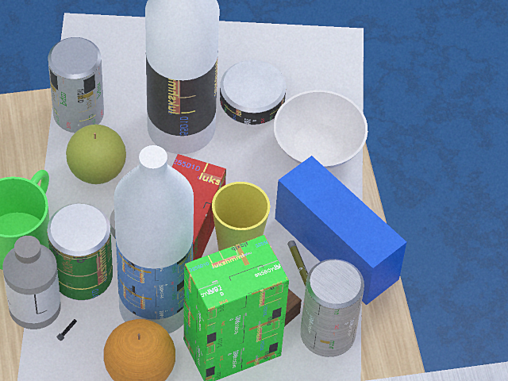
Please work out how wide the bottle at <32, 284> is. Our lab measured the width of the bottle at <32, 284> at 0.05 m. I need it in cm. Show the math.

Physical size = 5.0 cm (given)
So the width is 5.0 cm.
